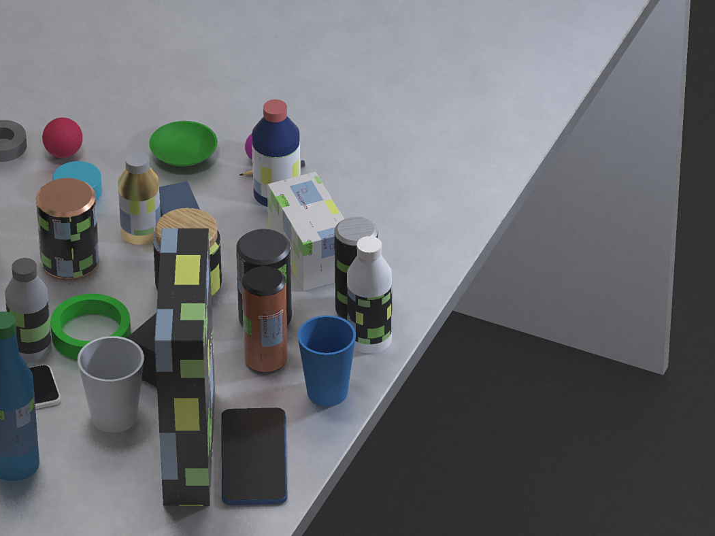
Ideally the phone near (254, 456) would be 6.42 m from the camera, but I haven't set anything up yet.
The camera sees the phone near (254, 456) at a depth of 4.9 m.
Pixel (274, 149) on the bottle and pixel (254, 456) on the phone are 0.47 m apart.
